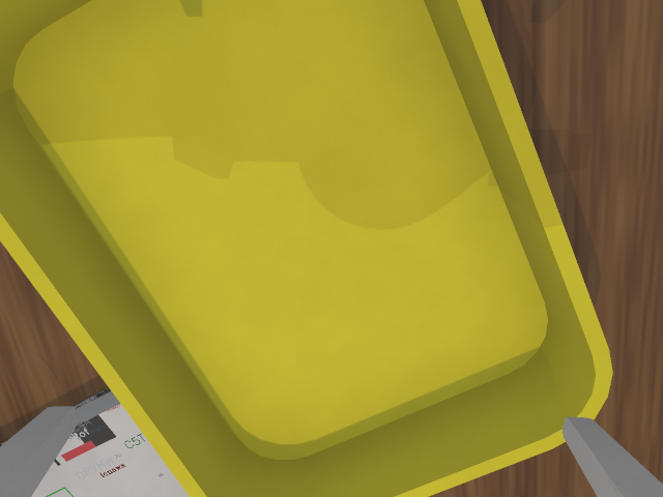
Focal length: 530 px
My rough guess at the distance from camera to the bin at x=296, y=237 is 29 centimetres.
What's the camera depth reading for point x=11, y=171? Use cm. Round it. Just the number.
23
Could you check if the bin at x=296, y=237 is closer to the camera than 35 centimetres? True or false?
True.
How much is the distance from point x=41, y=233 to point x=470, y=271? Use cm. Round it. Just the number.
21
